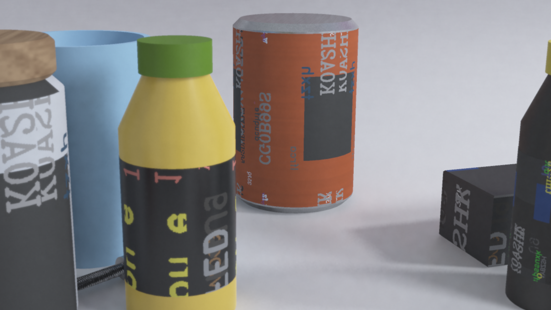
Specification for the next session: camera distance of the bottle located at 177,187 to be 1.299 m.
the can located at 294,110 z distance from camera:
0.446 m
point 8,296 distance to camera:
0.296 m
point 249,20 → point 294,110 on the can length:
0.058 m
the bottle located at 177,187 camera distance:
0.31 m
